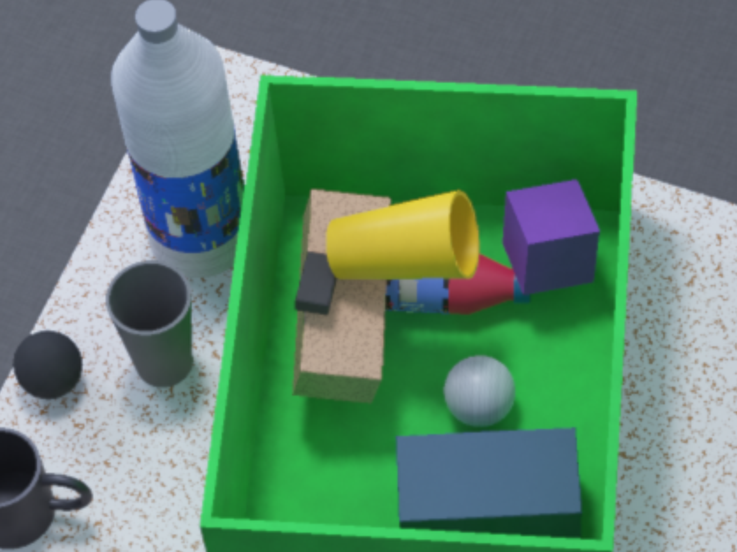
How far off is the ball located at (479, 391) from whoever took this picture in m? 2.2 m
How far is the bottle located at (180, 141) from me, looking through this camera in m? 2.16 m
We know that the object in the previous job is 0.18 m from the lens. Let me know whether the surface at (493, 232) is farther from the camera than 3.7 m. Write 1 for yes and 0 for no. 0
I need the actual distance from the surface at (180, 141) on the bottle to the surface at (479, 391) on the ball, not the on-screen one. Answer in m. 0.31 m
